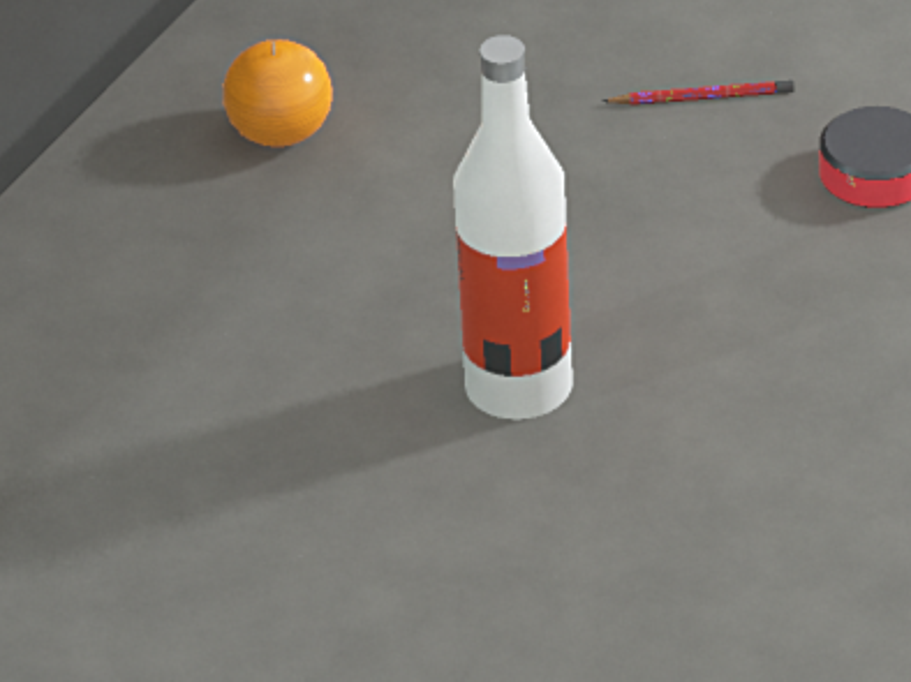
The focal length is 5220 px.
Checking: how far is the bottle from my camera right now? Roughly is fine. 357 cm
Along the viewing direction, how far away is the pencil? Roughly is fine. 394 cm
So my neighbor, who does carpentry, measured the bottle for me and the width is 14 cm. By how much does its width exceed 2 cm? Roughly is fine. 12 cm
